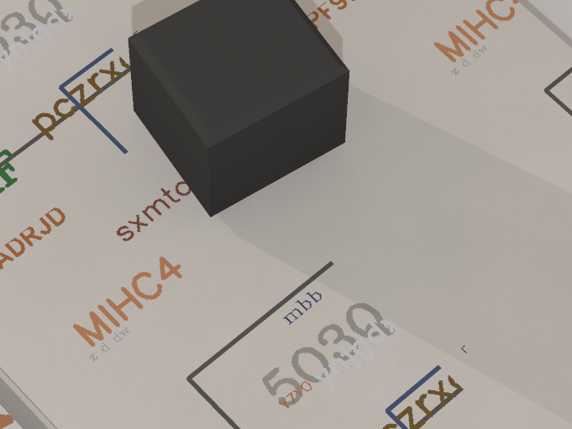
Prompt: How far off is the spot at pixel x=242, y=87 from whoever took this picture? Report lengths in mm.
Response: The depth is 450 millimeters.

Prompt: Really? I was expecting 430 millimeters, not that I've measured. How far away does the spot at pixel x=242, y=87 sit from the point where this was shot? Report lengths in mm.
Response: It's about 450 millimeters away.

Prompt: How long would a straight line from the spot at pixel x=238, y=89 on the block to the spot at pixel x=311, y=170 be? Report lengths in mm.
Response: It comes to 32 millimeters.

